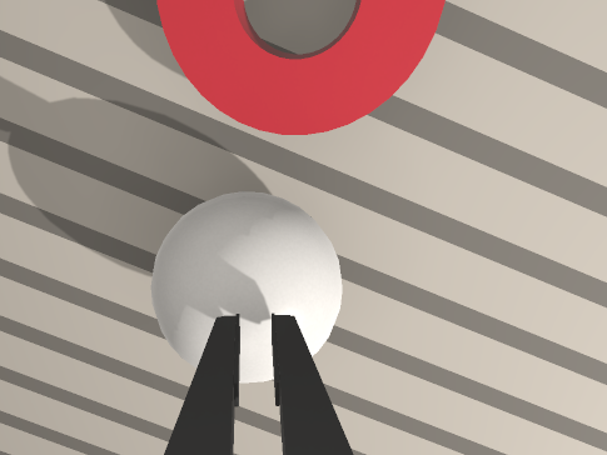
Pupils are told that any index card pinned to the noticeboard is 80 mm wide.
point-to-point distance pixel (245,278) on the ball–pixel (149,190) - 66 mm
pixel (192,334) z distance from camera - 120 mm
